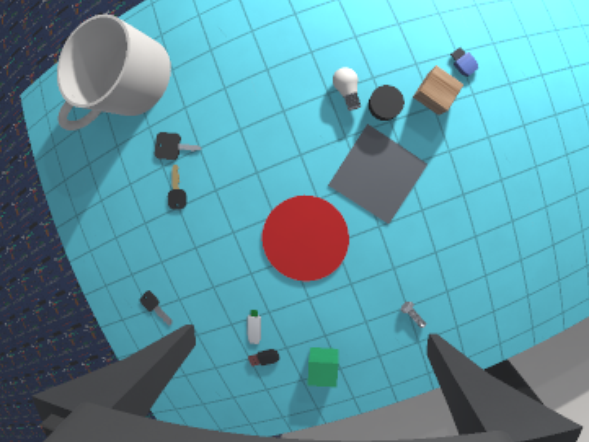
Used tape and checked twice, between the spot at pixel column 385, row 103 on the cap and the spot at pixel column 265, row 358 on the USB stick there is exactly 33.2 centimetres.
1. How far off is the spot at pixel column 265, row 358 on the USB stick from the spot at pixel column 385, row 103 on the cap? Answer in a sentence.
Going straight from the spot at pixel column 385, row 103 on the cap to the spot at pixel column 265, row 358 on the USB stick covers 33.2 centimetres.
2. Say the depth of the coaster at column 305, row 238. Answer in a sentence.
The distance from the camera to the coaster at column 305, row 238 is 39.7 centimetres.
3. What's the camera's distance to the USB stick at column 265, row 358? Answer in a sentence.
The distance from the camera to the USB stick at column 265, row 358 is 42.1 centimetres.
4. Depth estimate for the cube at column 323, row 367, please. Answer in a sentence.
In camera coordinates, the cube at column 323, row 367 has a depth of 38.9 centimetres.
